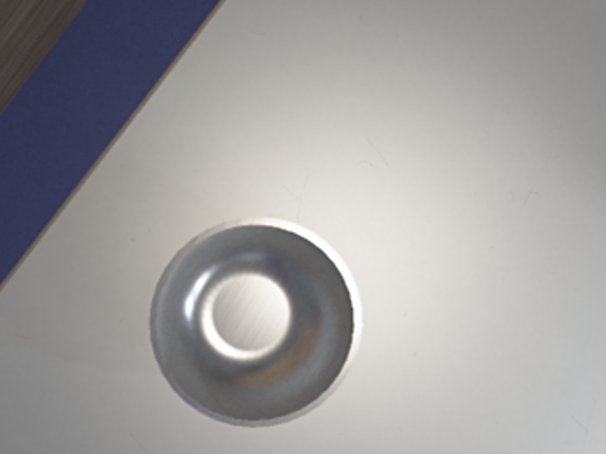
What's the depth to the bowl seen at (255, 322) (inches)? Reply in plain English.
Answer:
Depth: 14.8 inches.
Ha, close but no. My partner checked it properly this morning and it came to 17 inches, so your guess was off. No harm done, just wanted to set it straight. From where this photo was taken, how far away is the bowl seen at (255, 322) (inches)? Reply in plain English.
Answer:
That's 17 inches.
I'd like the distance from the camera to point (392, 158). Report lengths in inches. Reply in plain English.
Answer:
It's 17.4 inches away.
